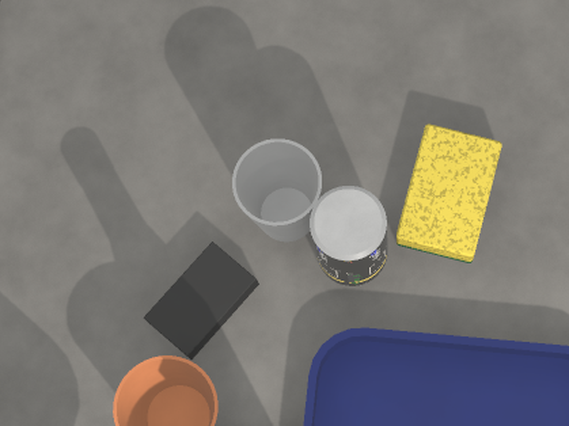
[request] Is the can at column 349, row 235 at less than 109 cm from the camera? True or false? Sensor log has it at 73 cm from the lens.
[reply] True
